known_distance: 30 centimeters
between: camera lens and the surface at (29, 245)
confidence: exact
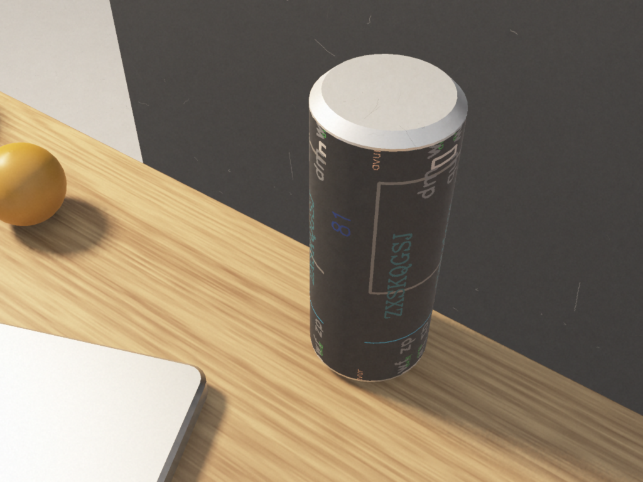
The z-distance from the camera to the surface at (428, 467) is 23.3 centimeters.
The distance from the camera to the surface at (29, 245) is 30 centimeters.
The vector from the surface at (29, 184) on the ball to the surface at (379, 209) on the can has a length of 15.7 centimeters.
